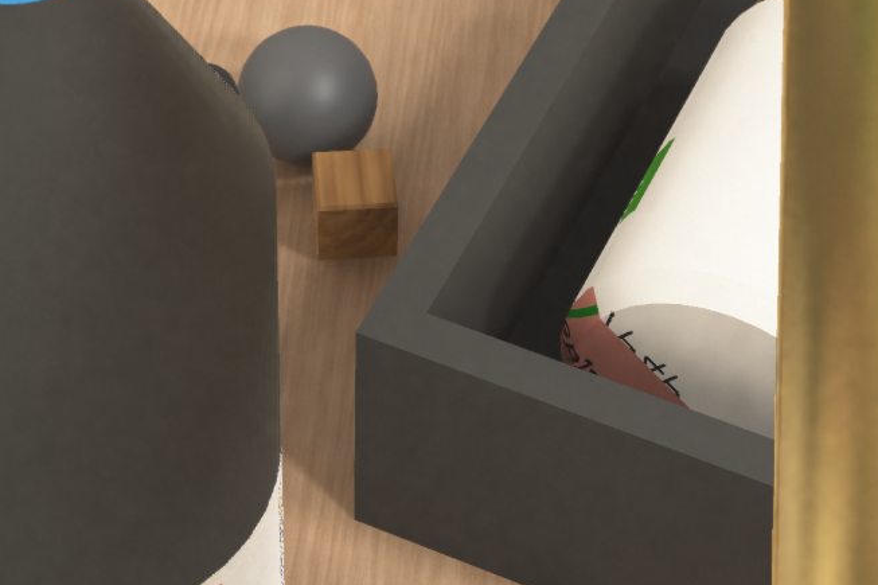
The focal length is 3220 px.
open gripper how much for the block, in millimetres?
23 millimetres
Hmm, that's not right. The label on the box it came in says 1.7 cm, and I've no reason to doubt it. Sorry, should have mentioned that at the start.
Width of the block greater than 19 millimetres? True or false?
false
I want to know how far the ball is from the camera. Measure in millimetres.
665 millimetres
